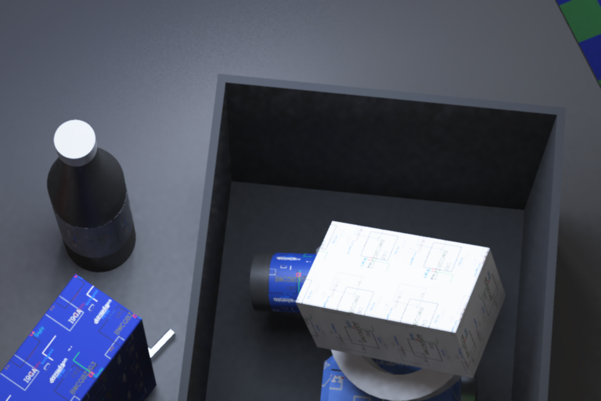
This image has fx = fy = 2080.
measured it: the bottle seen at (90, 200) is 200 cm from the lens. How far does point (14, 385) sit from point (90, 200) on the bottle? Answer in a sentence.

As the crow flies, point (90, 200) on the bottle to point (14, 385) is 21 cm.

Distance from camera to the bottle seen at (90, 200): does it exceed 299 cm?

Nope

